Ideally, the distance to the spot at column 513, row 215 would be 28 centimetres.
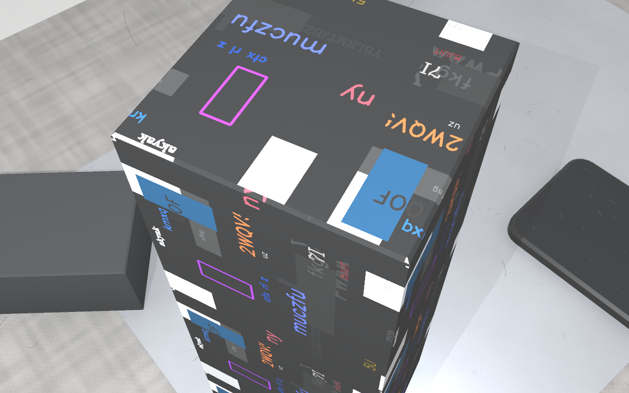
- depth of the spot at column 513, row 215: 35 centimetres
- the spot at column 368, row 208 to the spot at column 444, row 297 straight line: 21.7 centimetres
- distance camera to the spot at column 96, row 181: 32.6 centimetres
